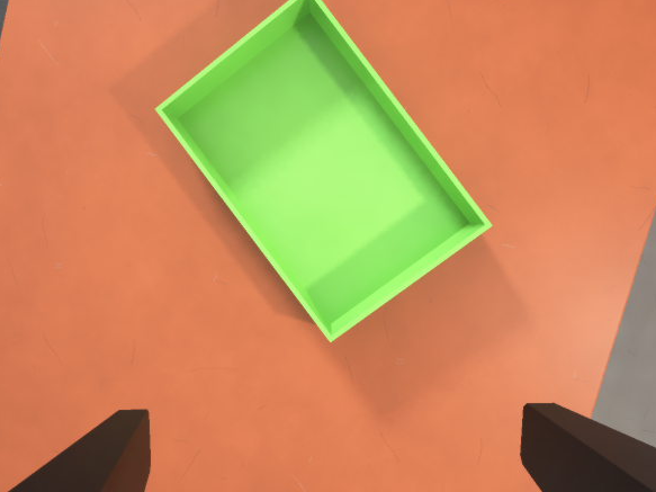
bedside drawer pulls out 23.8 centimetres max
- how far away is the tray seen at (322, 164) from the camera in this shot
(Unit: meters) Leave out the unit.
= 0.426
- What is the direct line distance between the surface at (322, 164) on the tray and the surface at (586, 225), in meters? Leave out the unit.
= 0.197
